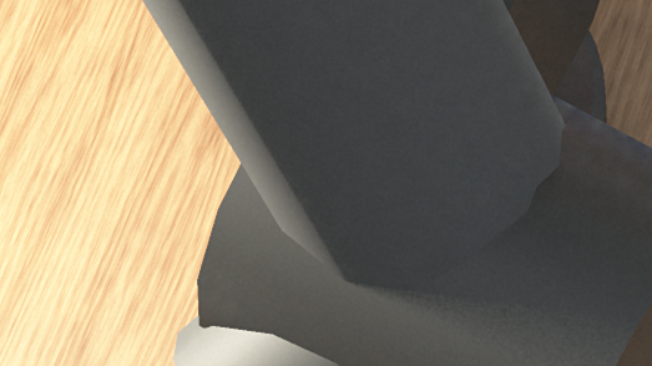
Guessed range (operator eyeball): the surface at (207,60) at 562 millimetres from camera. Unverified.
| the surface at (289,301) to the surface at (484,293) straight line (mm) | 51 |
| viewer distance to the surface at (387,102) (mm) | 600 |
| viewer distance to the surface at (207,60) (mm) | 600 |
